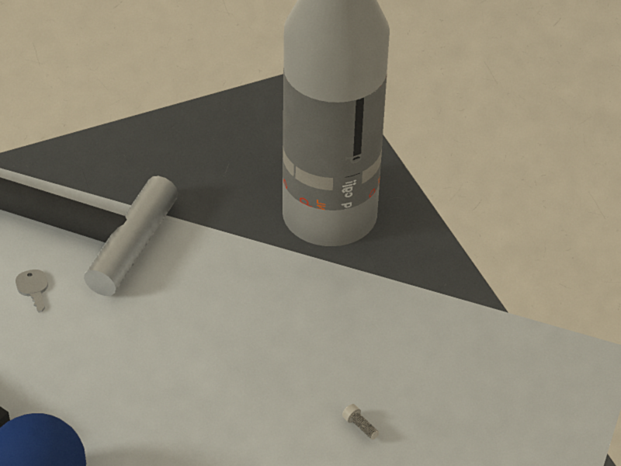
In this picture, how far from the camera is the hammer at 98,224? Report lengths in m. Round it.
1.26 m

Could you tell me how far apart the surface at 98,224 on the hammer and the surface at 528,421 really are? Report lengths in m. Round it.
0.36 m

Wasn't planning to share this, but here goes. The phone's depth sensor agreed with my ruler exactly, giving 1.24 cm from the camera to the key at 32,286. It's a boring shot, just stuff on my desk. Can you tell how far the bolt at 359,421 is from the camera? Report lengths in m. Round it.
1.15 m

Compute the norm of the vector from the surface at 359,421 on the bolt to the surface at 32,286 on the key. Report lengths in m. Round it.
0.28 m

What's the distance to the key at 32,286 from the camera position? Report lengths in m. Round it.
About 1.24 m, going by the photo. Is 1.24 cm a typo?

